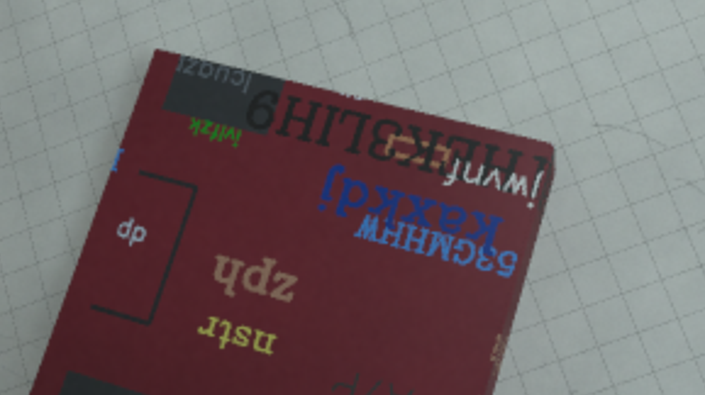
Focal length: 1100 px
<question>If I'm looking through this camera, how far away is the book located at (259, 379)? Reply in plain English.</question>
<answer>Around 12.4 inches.</answer>
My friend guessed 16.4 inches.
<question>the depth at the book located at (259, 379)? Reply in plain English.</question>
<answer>12.4 inches.</answer>
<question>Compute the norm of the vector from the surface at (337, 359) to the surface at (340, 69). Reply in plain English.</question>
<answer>4.1 inches</answer>
